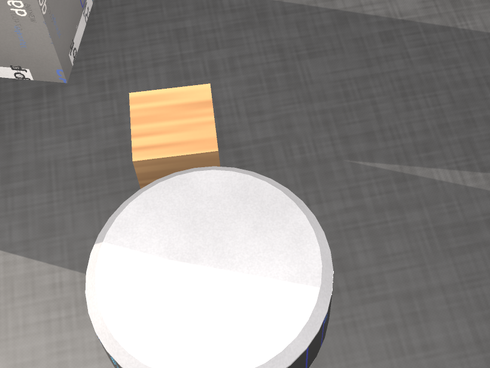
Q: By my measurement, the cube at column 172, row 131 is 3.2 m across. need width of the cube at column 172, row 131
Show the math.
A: 3.2 m can't be right, so I'll go by the picture.
Depth ≈ 31.1 cm
Endpoints: (131, 141), (215, 130)
Apparent span = √((215 - 131)² + (141 - 130)²) = 85 px
Focal length ≈ 820 px
Physical span = depth · apparent span / focal length = 31.1 · 85 / 820 = 3.2 cm
